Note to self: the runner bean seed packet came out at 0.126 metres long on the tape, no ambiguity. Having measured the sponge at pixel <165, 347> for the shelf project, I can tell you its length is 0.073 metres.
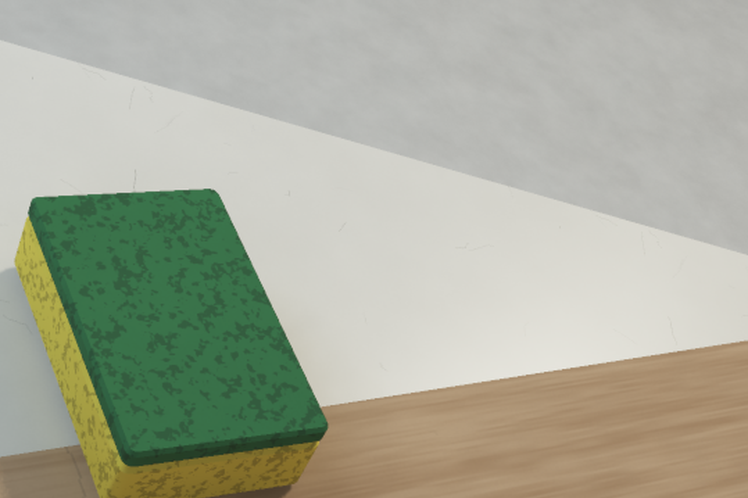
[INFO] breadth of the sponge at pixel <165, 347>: 0.049 metres
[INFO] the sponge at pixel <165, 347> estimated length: 0.073 metres
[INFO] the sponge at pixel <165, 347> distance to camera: 0.312 metres
